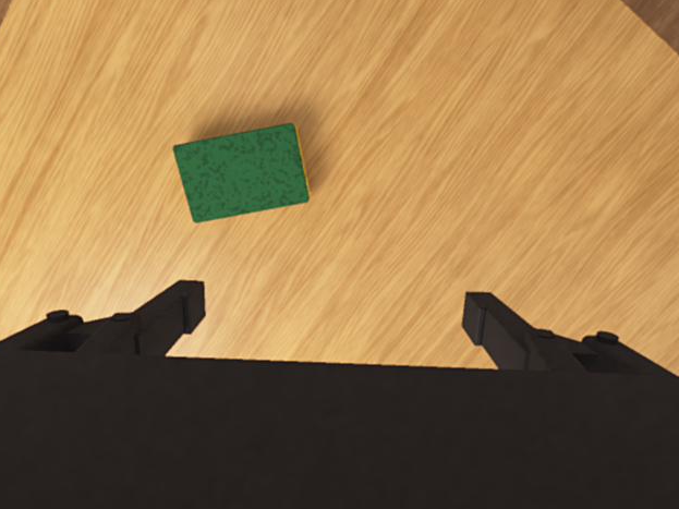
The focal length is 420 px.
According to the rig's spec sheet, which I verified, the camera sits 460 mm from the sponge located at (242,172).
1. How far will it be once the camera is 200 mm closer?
260 mm
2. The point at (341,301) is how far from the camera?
Approx. 547 mm
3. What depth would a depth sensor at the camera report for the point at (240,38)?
Approx. 461 mm
